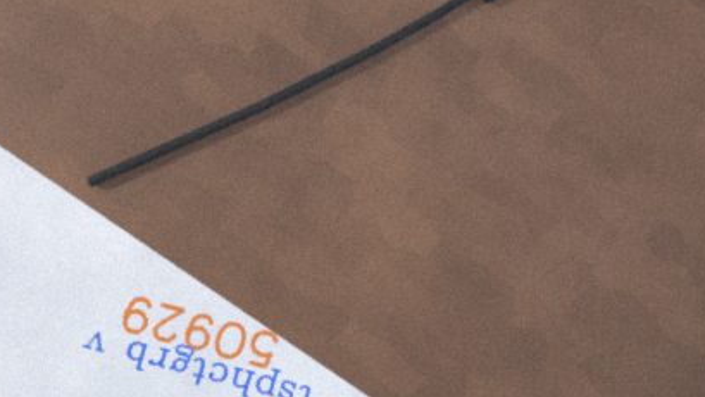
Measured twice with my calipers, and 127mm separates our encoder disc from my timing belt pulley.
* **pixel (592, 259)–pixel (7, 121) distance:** 256mm
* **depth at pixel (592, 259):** 294mm
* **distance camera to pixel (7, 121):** 291mm
